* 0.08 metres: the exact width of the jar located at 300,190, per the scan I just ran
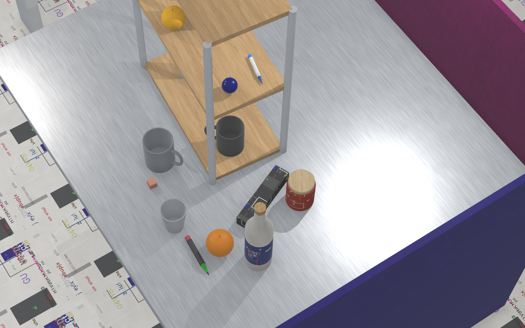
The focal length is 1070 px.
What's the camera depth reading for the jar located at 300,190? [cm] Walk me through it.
Physical size ≈ 8.0 cm, as given
Edge pixels: (286, 189), (314, 191)
Size in the image = √((314 - 286)² + (191 - 189)²) = 28 px
Depth = focal length × physical size / size in the image = 1070 × 8.0 / 28 = 305.7 cm
